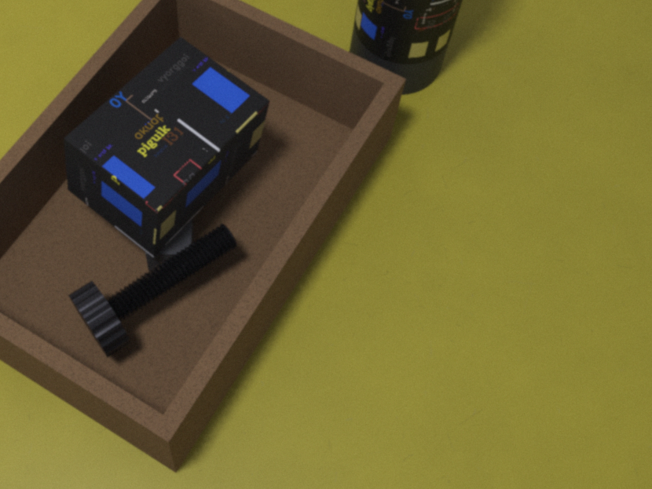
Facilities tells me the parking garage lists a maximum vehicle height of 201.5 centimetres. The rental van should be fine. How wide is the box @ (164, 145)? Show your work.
Depth ~ 62.1 cm
Opposite edges: (95, 211), (231, 73)
Span in the image = sqrt((231 - 95)**2 + (211 - 73)**2) = 194 px
Focal length ~ 920 px
True span = depth * span in the image / focal length = 62.1 * 194 / 920 = 13.1 cm
